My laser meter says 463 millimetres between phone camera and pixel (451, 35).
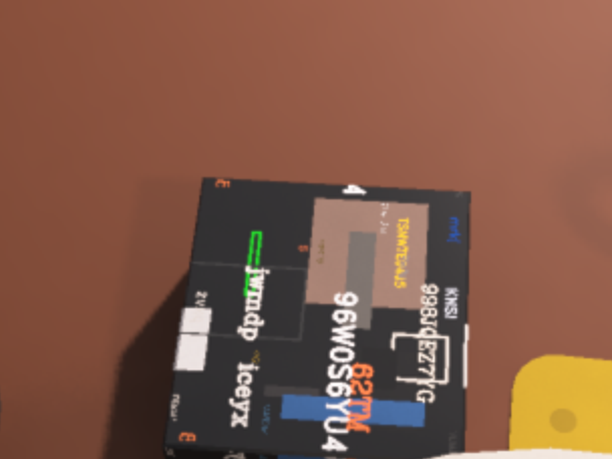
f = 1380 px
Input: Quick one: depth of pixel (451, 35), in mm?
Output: 463 millimetres.
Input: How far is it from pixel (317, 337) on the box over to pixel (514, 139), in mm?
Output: About 114 millimetres.
